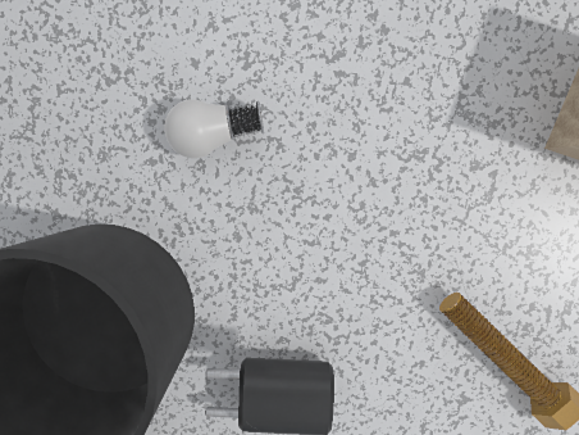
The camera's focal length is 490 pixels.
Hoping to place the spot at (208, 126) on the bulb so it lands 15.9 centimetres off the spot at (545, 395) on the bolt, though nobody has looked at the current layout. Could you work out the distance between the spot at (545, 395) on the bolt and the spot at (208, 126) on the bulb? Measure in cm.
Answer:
Approximately 18.8 cm.
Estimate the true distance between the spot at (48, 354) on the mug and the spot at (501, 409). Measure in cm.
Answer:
Approximately 21.9 cm.
